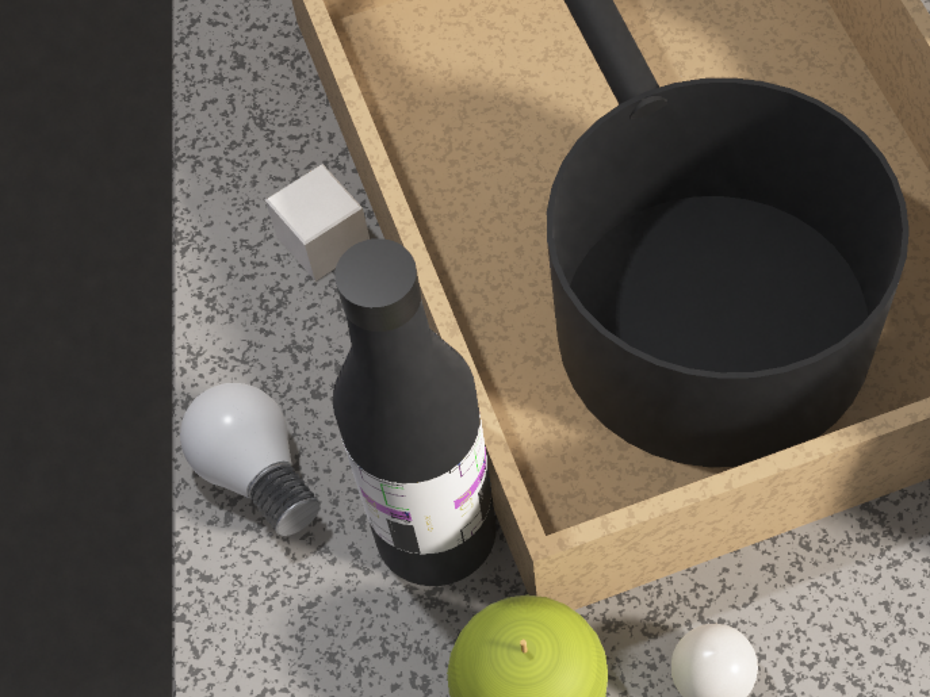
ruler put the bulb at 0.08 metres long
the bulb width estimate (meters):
0.047
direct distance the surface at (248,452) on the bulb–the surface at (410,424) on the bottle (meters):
0.167
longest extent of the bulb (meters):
0.08
